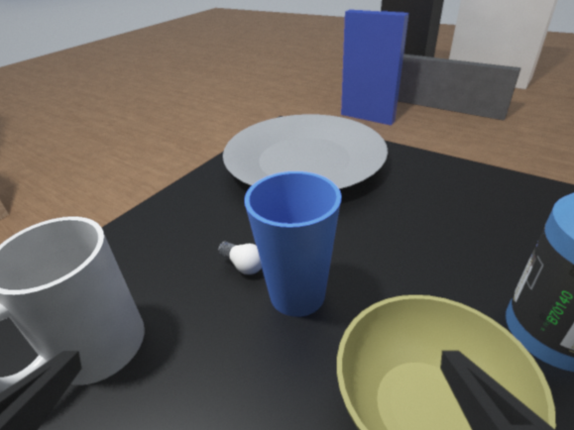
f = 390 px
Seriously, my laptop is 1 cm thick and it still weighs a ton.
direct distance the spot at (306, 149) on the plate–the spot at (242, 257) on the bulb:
24 cm.
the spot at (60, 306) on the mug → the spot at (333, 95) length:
267 cm.
